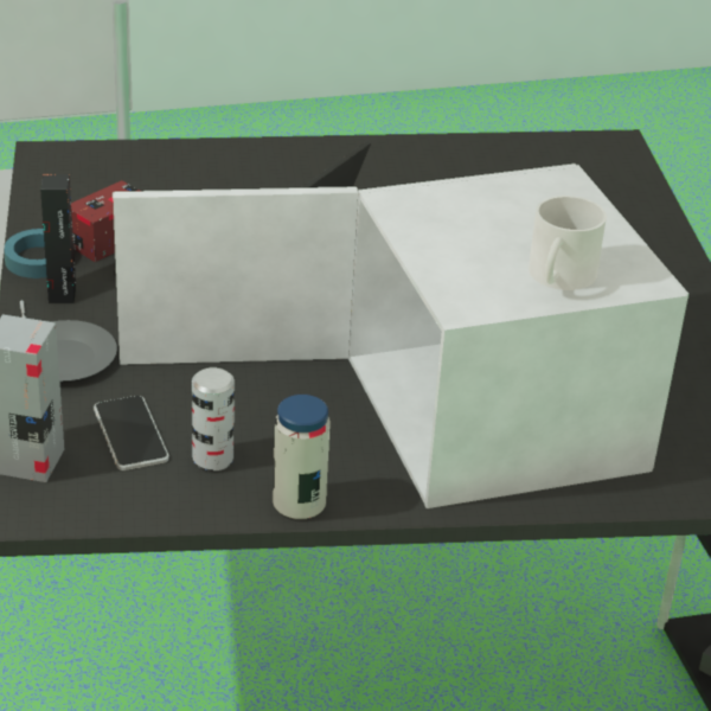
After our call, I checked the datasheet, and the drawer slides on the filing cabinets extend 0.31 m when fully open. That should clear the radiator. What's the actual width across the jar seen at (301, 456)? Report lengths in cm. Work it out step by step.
Distance ~ 201.0 cm
Edge pixels: (275, 456), (327, 457)
Size in the image = sqrt((327 - 275)**2 + (457 - 456)**2) = 52 px
Focal length ~ 1640 px
Actual size = distance * size in the image / focal length = 201.0 * 52 / 1640 = 6.4 cm
